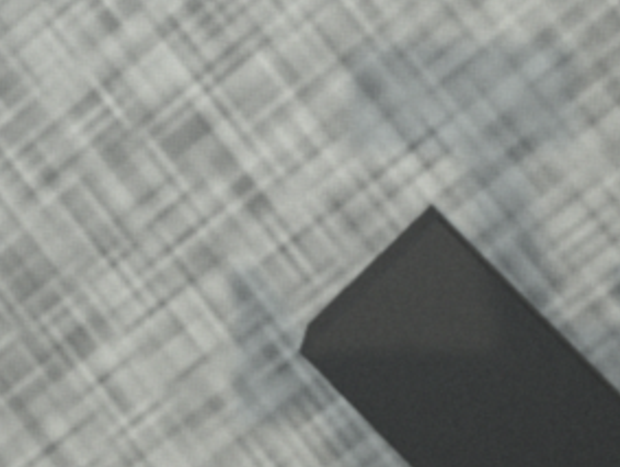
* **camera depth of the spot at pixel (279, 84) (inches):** 9.2
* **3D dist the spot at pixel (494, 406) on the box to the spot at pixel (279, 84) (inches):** 4
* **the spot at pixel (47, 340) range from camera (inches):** 9.9
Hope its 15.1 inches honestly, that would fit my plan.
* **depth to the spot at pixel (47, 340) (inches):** 9.9
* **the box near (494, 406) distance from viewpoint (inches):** 8.4
